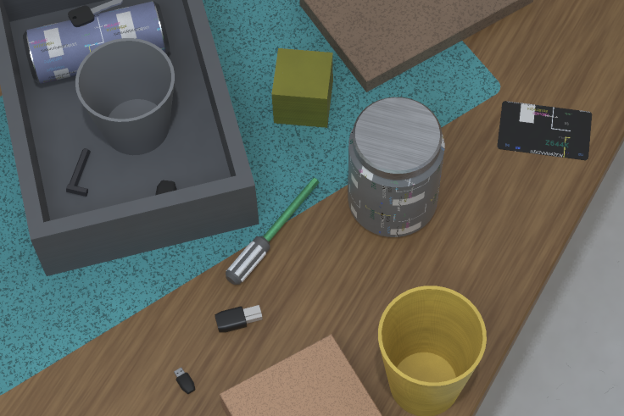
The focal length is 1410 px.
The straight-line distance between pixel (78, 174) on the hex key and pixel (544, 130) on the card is 0.44m.
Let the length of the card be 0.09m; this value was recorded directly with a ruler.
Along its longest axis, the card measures 0.09m.
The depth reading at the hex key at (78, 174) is 1.39m.
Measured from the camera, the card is 1.41m away.
